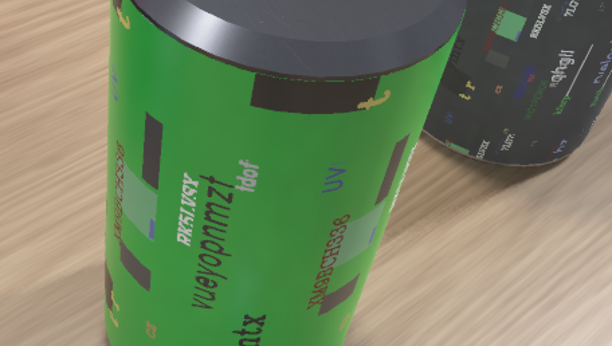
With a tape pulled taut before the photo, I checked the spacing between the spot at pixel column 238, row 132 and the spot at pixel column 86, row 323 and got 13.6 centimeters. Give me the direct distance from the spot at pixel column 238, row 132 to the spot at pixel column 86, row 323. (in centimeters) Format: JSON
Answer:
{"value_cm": 13.6}
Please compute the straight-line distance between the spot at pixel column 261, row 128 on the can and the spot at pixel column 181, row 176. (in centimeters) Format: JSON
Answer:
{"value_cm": 2.8}
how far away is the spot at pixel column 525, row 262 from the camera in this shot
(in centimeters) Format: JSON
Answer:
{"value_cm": 35.5}
